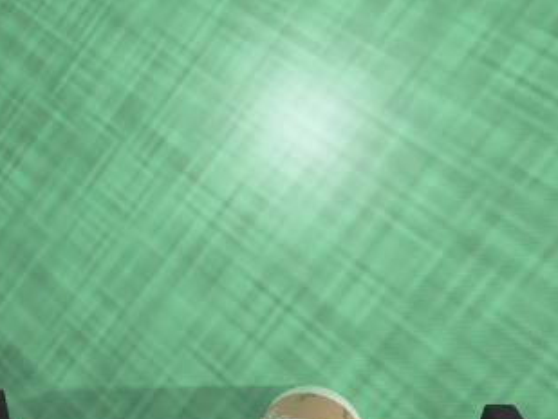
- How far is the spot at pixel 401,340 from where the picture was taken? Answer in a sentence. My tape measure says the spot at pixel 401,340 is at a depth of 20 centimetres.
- The depth of the spot at pixel 401,340 is 20 centimetres.
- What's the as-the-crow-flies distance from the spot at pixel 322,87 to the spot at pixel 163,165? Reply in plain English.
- Straight-line distance, the spot at pixel 322,87 to the spot at pixel 163,165: 7 centimetres.
